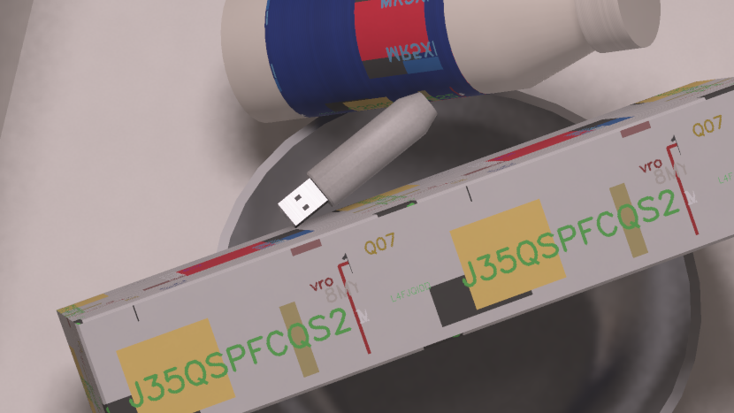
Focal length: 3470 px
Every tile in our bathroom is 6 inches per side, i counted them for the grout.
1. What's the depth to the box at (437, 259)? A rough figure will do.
The camera is 36 inches from the box at (437, 259).
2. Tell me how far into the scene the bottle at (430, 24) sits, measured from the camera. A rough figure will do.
It's 39 inches away.
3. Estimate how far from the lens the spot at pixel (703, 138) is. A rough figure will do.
Around 36 inches.
